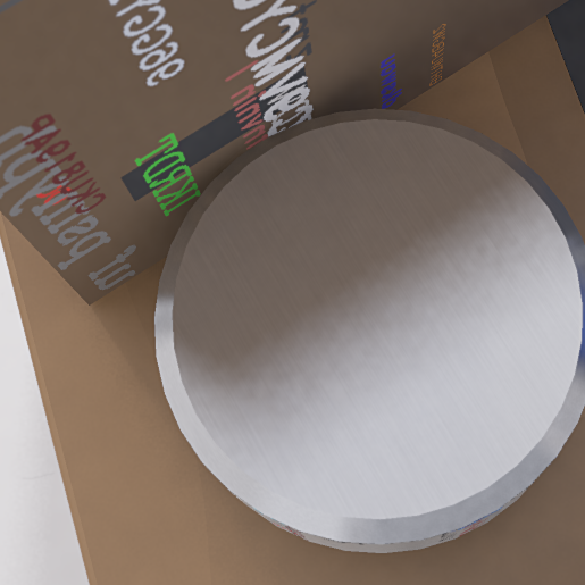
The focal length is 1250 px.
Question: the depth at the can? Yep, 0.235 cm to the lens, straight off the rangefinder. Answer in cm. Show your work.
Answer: 0.235 cm can't be right, so I'll go by the picture.
Actual size ≈ 8.4 cm
Opposite edges: (214, 178), (540, 474)
Size in pixels = sqrt((540 - 214)^2 + (474 - 178)^2) = 440 px
Depth = focal length * actual size / size in pixels = 1250 * 8.4 / 440 = 23.9 cm
